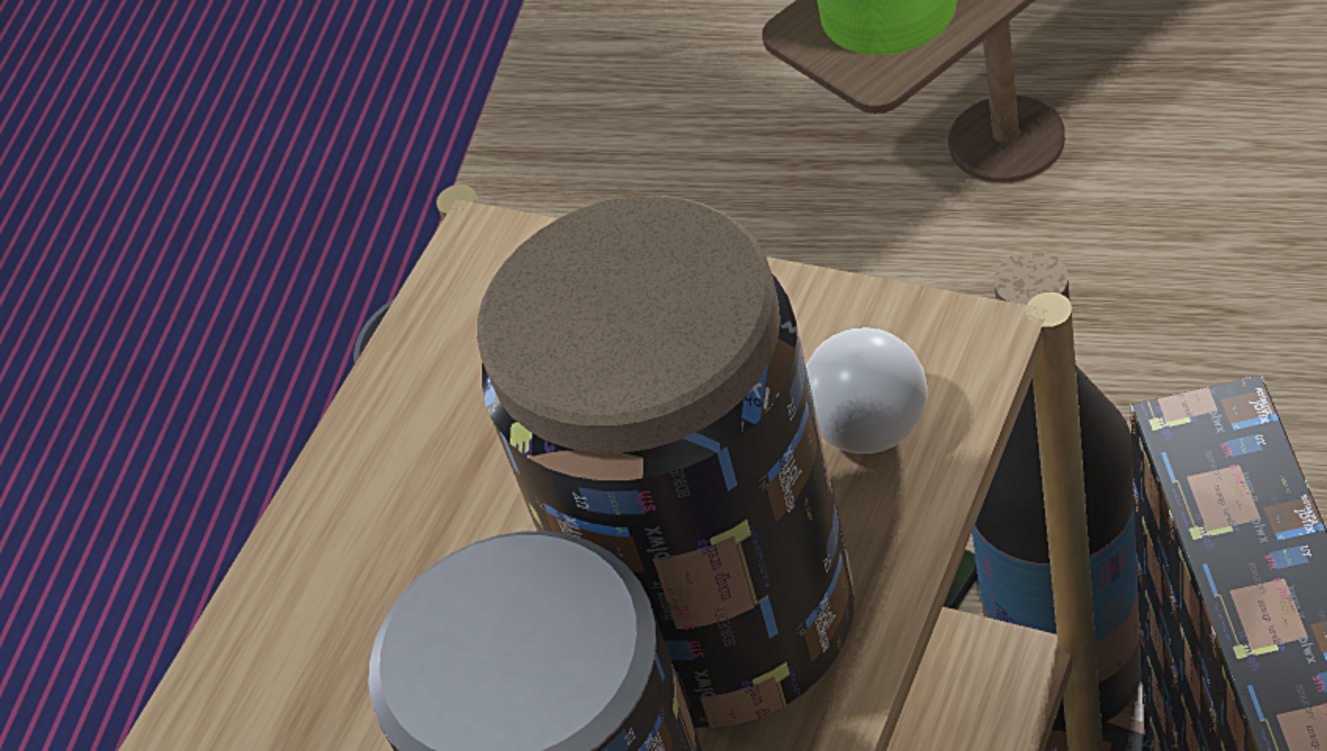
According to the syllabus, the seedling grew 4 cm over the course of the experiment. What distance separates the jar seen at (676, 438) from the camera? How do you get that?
Actual size ≈ 8.1 cm
Edge pixels: (533, 518), (813, 405)
Apparent size = √((813 - 533)² + (518 - 405)²) = 302 px
Focal length ≈ 2180 px
Distance from the camera = focal length · actual size / apparent size = 2180 · 8.1 / 302 = 58.5 cm
